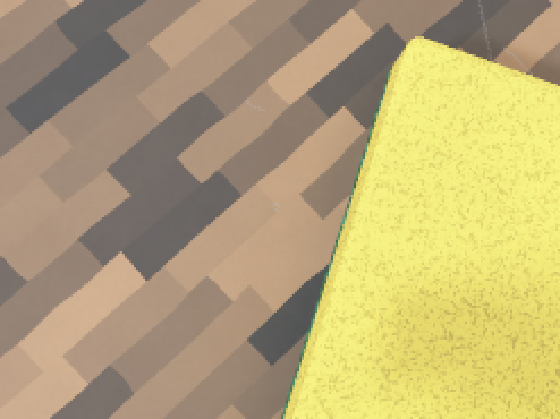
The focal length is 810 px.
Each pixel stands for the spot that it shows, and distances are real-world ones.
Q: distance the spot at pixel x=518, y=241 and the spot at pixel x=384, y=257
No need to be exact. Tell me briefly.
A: Roughly 3 cm.
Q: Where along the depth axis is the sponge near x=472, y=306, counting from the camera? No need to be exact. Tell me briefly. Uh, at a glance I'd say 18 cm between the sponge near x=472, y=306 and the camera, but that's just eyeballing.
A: Roughly 17 cm from the viewpoint.
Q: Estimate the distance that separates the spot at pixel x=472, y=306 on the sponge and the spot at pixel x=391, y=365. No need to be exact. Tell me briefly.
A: About 2 cm.
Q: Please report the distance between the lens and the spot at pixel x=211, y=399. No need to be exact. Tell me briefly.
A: 19 cm, roughly.
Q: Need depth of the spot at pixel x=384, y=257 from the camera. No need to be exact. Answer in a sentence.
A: That's 17 cm.
